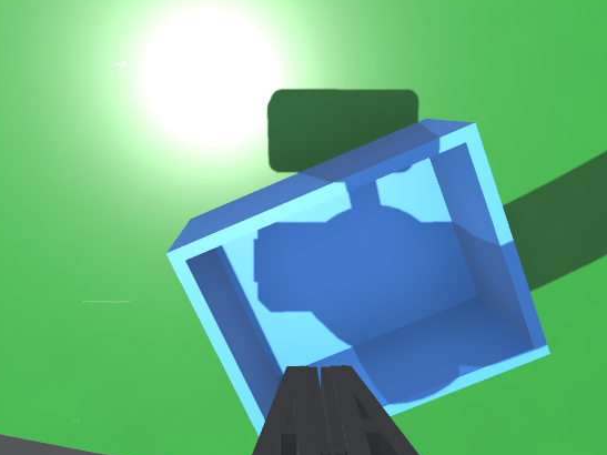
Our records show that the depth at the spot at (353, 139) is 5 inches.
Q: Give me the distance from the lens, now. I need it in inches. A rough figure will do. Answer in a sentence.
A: The spot at (353, 139) is at a depth of 5 inches.
